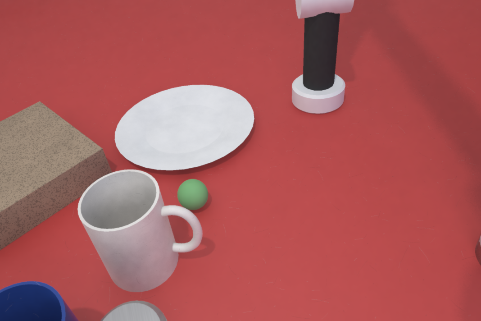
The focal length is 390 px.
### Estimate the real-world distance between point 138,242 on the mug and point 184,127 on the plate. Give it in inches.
11.7

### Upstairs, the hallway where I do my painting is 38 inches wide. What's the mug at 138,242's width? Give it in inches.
3.7

